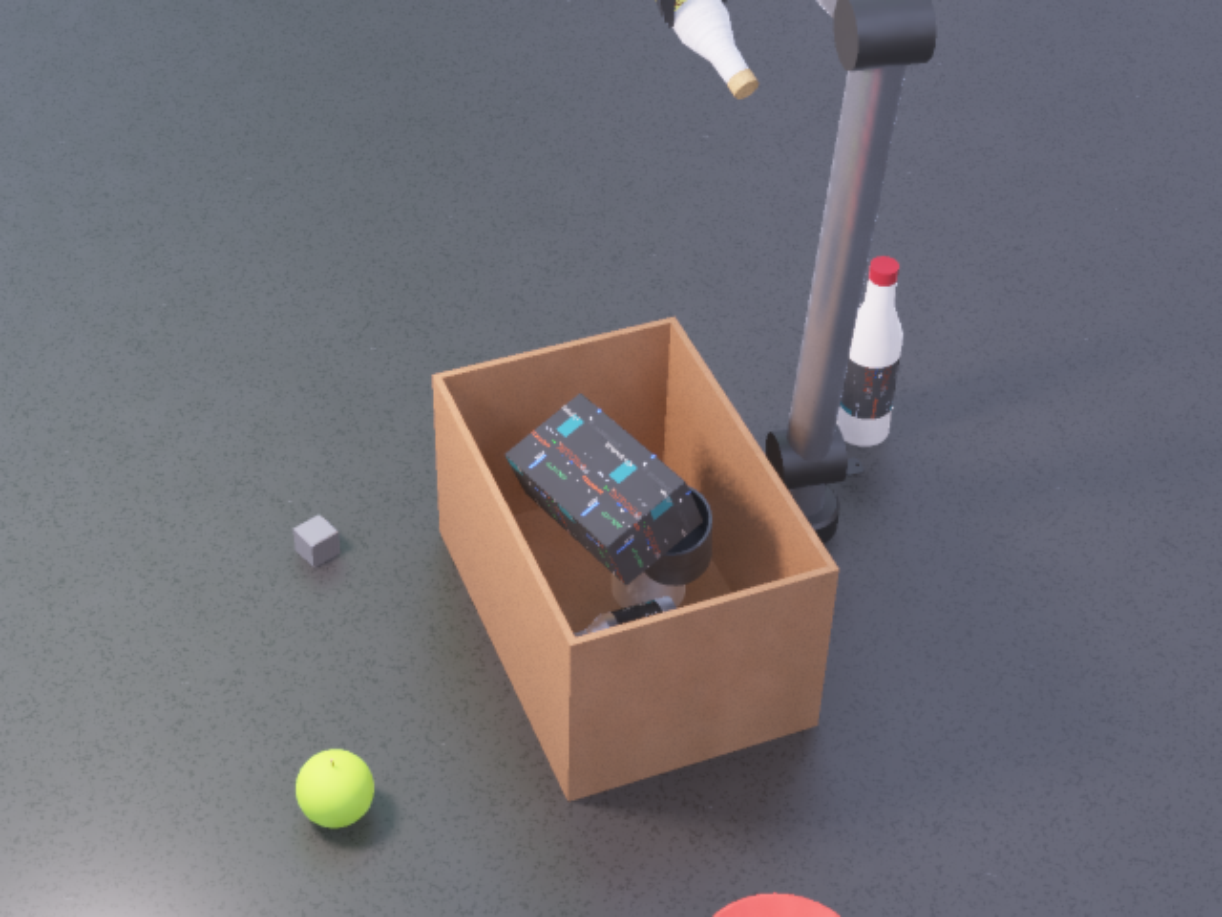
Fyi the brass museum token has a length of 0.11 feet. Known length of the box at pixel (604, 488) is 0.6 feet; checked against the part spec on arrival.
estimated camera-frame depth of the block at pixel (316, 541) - 7.4 feet.
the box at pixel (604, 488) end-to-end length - 0.6 feet.
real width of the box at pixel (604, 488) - 0.4 feet.
